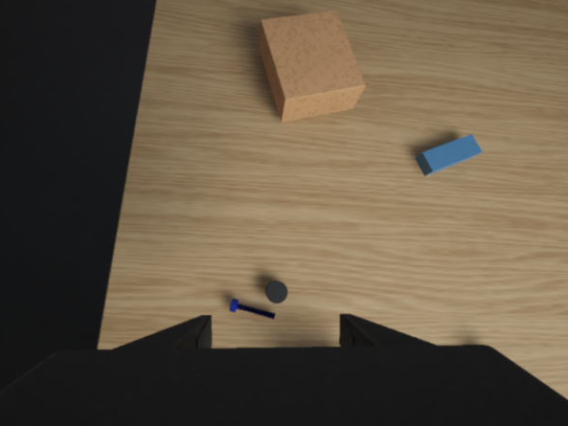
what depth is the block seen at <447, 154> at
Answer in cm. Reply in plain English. Somewhere near 28.4 centimeters.
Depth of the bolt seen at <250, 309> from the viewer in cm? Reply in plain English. About 22.9 centimeters from the camera.
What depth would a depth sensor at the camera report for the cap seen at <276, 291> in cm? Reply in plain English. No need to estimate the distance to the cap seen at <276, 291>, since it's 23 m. It looks closer to 23 centimeters, so I'd double-check that 23 m.
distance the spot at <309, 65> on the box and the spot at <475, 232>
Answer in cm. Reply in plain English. It's about 24.5 centimeters.
